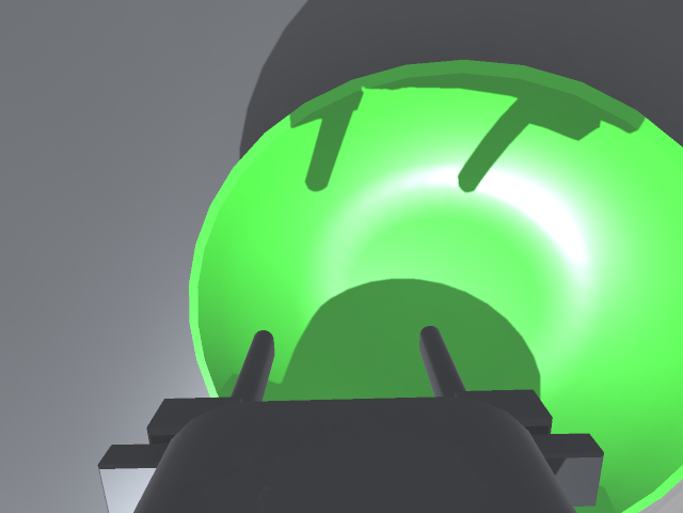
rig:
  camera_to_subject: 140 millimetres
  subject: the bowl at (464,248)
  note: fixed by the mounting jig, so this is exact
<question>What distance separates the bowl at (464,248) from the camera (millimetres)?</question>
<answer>The distance from the camera to the bowl at (464,248) is 140 millimetres.</answer>
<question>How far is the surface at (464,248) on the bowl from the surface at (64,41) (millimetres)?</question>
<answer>The Euclidean distance from the surface at (464,248) on the bowl to the surface at (64,41) measures 143 millimetres.</answer>
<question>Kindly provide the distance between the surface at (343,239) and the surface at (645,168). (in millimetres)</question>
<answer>The Euclidean distance from the surface at (343,239) to the surface at (645,168) measures 82 millimetres.</answer>
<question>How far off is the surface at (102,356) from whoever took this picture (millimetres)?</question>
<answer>The surface at (102,356) sits 188 millimetres from the camera.</answer>
